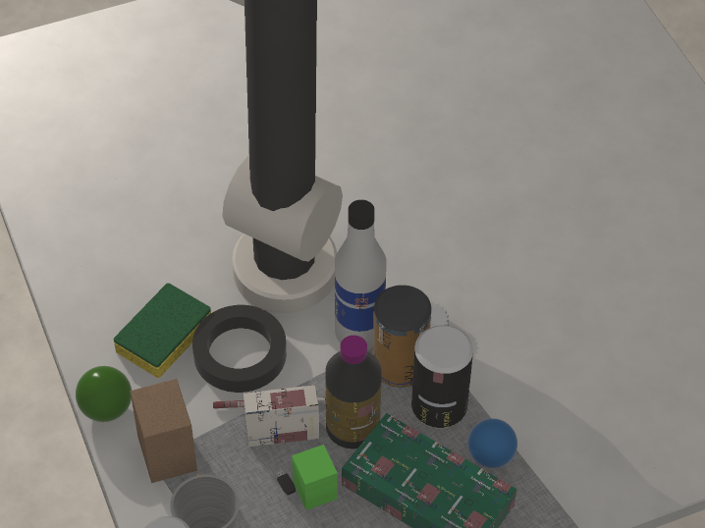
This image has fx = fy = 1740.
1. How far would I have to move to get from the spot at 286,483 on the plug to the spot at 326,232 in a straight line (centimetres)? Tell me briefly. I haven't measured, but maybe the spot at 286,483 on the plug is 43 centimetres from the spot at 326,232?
Just about 31 centimetres.
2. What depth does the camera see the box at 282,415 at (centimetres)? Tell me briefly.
Maybe 198 centimetres.
